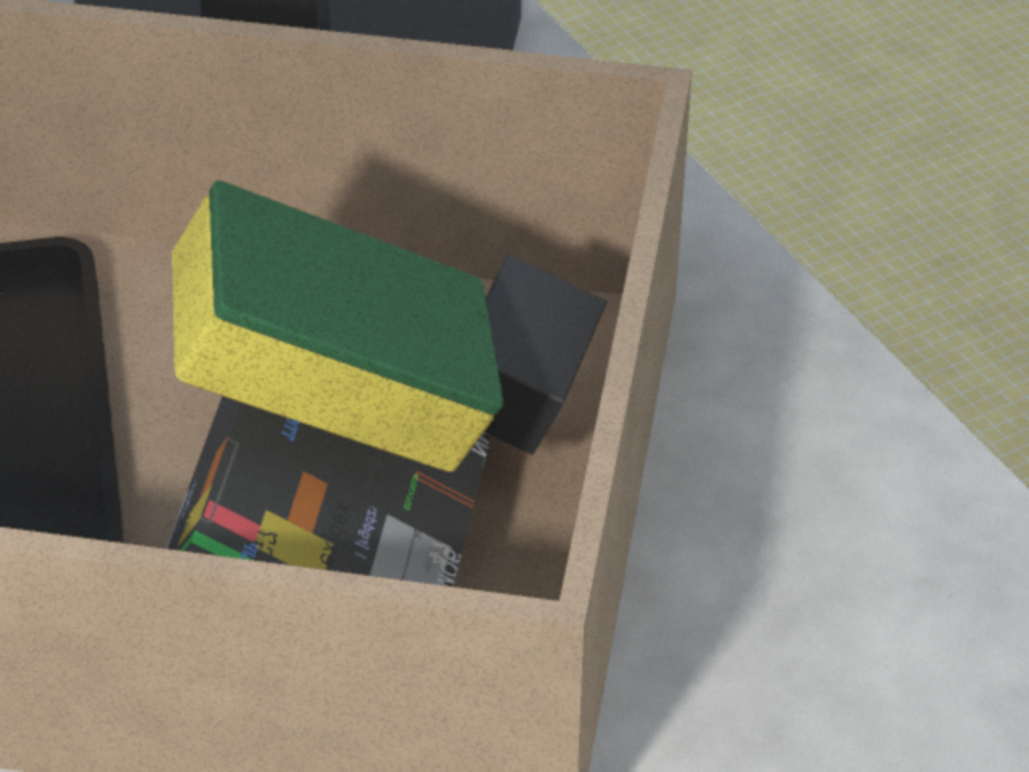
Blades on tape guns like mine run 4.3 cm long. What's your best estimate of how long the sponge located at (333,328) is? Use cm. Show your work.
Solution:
Distance from the camera ≈ 86.9 cm
Endpoints: (172, 270), (500, 393)
Span in pixels = √((500 − 172)² + (393 − 270)²) = 350 px
Focal length ≈ 2450 px
Actual span = distance from the camera × span in pixels / focal length = 86.9 × 350 / 2450 = 12.4 cm
